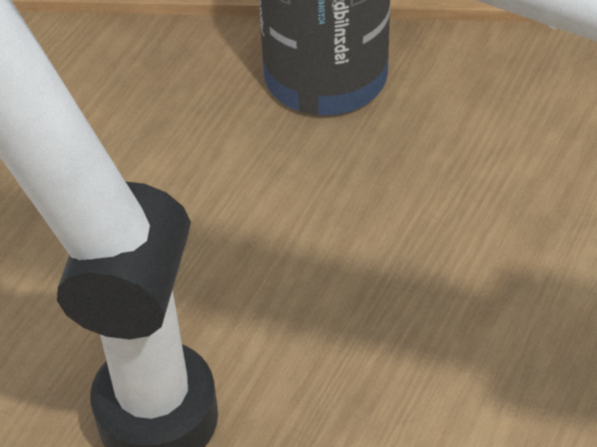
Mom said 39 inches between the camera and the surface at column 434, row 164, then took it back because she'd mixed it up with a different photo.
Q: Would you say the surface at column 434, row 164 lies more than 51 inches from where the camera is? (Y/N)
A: N
